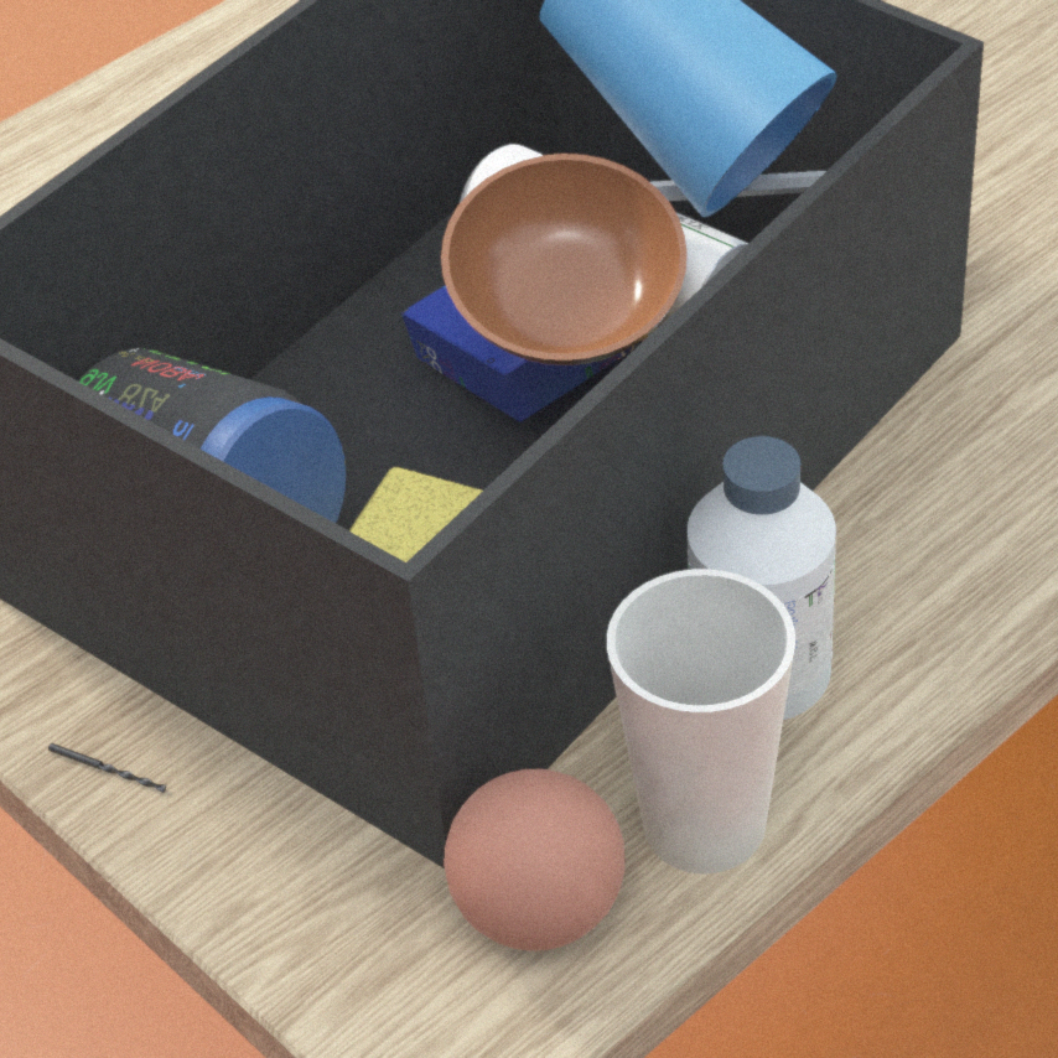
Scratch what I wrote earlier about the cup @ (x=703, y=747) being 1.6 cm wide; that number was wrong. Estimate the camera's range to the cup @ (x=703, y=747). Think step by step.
Real span ≈ 6.0 cm
Edge pixels: (620, 707), (779, 733)
Span in pixels = √((779 − 620)² + (733 − 707)²) = 161 px
Focal length ≈ 2620 px
Depth = focal length × real span ÷ span in pixels = 2620 × 6.0 ÷ 161 = 97.6 cm
